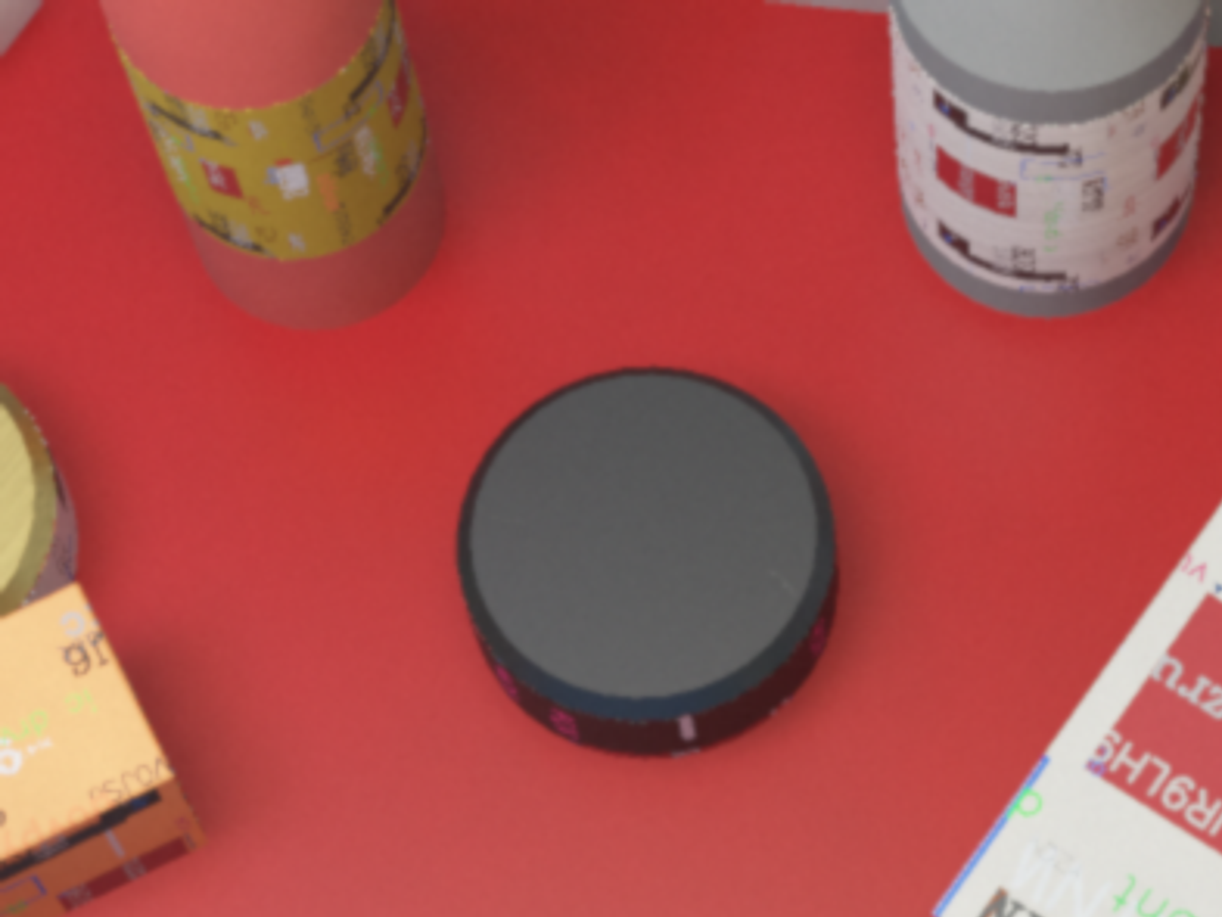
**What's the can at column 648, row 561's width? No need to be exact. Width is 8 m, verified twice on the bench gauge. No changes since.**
It looks closer to 8 cm, so I'd double-check that 8 m.

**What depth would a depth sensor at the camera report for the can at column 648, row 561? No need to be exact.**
Roughly 104 cm.

